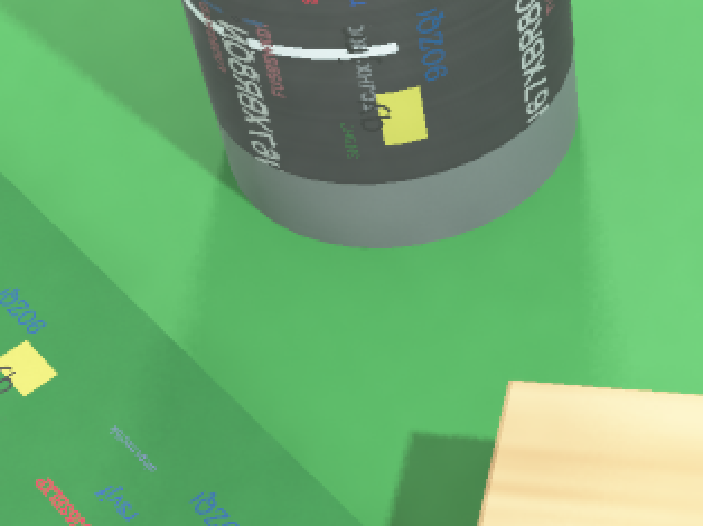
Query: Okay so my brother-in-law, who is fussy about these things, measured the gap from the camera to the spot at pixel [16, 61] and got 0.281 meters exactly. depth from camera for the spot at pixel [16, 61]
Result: 0.281 meters.
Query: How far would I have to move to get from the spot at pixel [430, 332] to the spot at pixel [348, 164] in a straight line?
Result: 0.025 meters.
